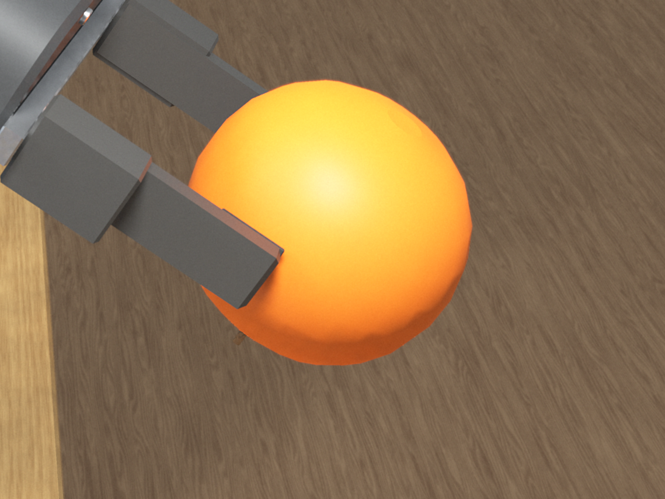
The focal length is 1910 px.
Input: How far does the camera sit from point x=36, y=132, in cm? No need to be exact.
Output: 48 cm
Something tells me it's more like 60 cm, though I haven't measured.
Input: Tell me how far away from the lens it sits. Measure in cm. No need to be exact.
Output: 48 cm
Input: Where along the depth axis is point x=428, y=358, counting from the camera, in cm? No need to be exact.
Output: 290 cm
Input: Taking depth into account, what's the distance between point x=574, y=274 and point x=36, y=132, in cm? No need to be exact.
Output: 270 cm
